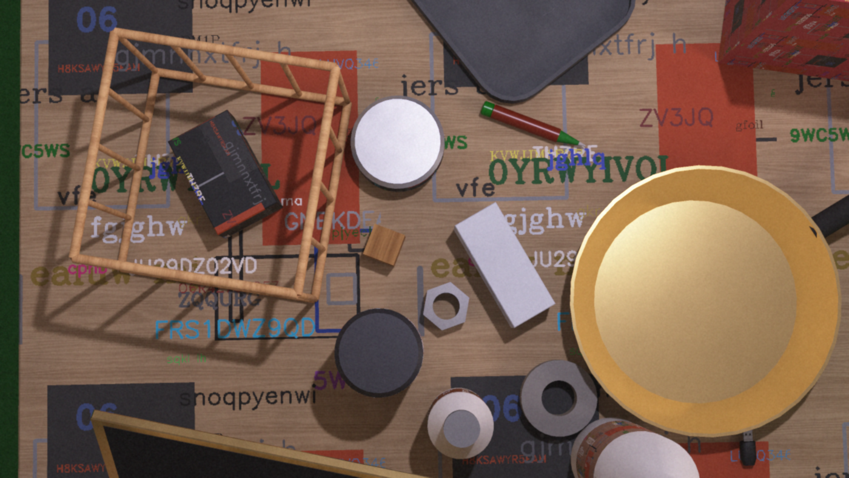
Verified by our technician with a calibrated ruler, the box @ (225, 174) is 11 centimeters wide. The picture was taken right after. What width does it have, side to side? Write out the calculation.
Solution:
Actual size = 11.0 cm (from the question)
Answer: 11.0 cm
